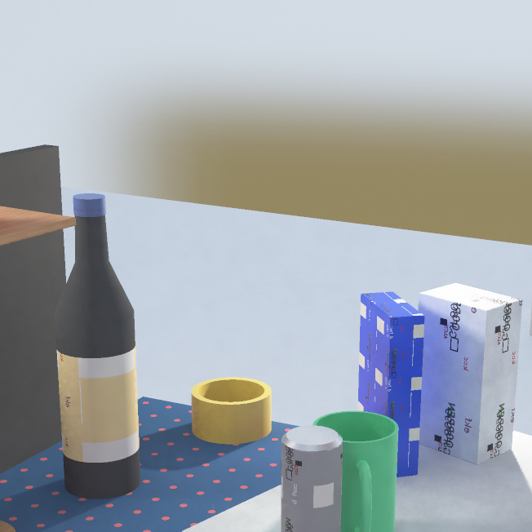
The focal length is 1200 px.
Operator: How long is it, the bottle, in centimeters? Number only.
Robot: 30.7
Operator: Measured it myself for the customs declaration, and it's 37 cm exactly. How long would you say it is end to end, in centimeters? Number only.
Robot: 37
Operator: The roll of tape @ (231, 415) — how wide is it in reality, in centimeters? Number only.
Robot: 10.8
